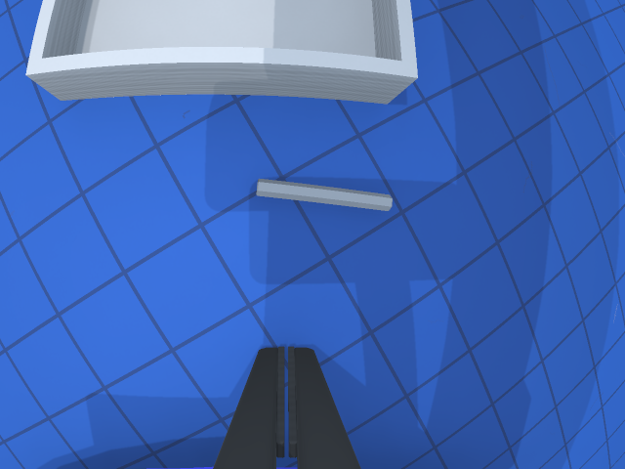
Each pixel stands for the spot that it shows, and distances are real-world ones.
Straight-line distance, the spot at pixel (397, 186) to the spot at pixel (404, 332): 0.042m.
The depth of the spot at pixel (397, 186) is 0.108m.
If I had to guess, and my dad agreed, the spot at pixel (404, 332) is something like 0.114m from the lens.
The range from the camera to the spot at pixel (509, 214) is 0.115m.
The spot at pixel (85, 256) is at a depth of 0.093m.
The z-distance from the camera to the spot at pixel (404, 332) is 0.109m.
